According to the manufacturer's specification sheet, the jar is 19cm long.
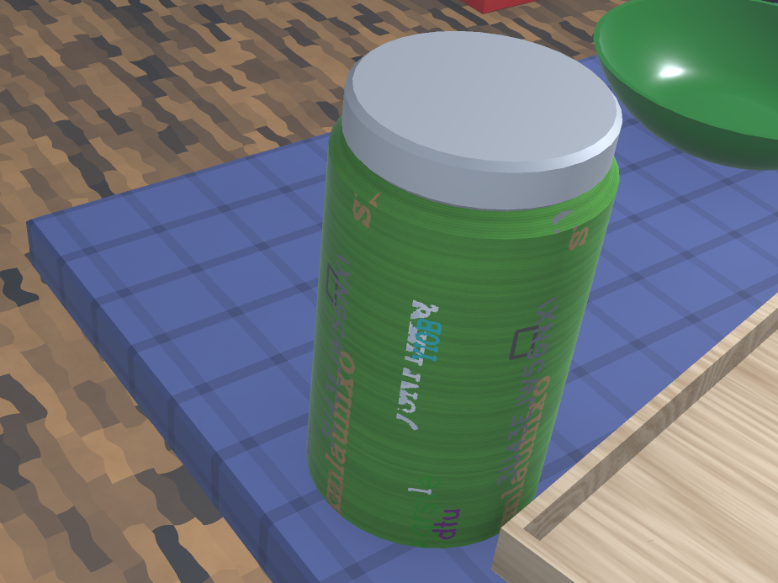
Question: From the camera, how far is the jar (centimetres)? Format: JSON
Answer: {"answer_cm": 35.3}

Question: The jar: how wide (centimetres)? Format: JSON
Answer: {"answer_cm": 9.2}

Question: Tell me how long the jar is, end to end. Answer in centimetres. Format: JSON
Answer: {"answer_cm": 19}

